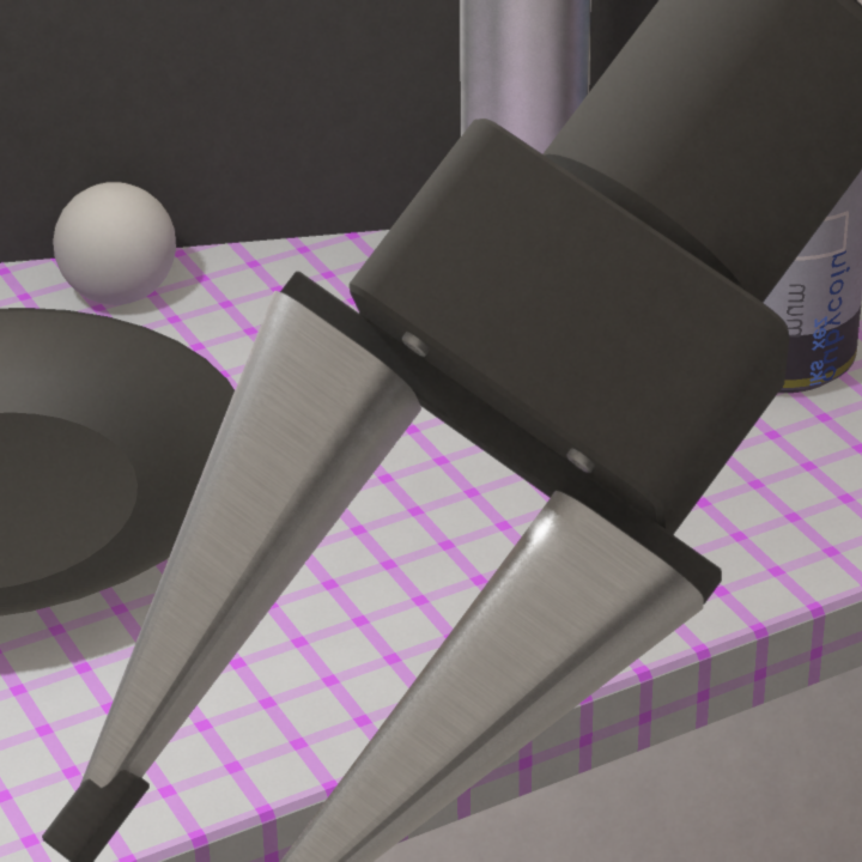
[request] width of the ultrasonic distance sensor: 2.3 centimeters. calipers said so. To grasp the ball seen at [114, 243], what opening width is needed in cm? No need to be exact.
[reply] 4 centimeters
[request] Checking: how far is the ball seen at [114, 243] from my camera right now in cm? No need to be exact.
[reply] 91 centimeters
